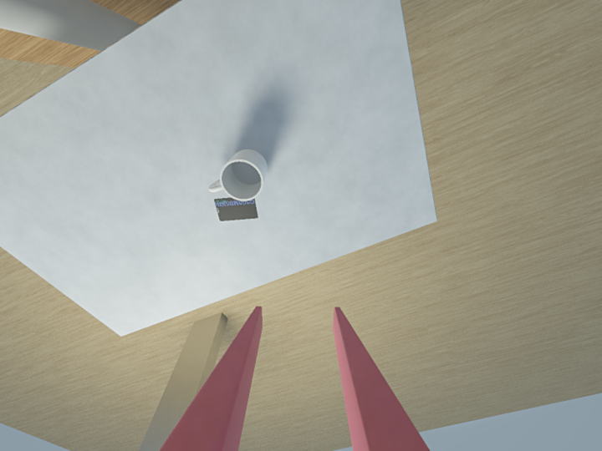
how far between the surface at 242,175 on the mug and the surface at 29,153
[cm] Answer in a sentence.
The segment joining the surface at 242,175 on the mug and the surface at 29,153 has a length of 39.1 cm.
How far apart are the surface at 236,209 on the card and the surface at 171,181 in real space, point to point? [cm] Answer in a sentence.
The distance from the surface at 236,209 on the card to the surface at 171,181 is 13.6 cm.
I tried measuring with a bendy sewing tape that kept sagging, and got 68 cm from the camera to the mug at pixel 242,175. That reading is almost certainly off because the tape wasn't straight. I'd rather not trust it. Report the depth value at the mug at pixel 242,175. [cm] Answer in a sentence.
Along the camera's viewing axis, the mug at pixel 242,175 is 46.1 cm out.
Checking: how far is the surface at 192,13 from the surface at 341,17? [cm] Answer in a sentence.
The direct distance between the surface at 192,13 and the surface at 341,17 works out to 22.2 cm.
